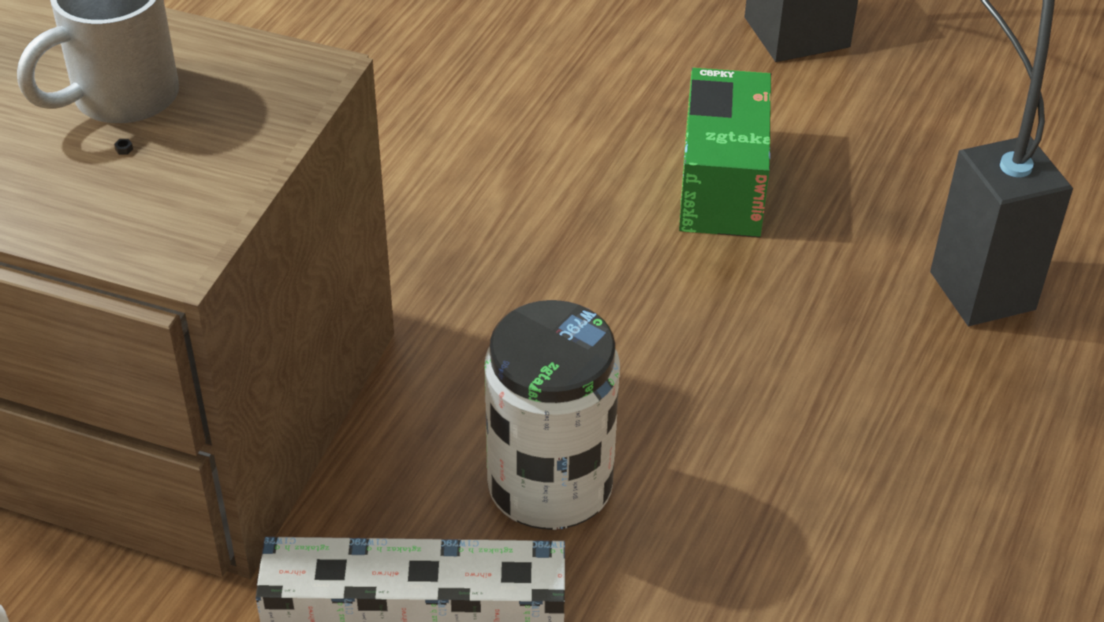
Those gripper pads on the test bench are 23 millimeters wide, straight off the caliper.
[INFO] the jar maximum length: 160 millimeters
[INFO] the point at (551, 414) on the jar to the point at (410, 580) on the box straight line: 142 millimeters
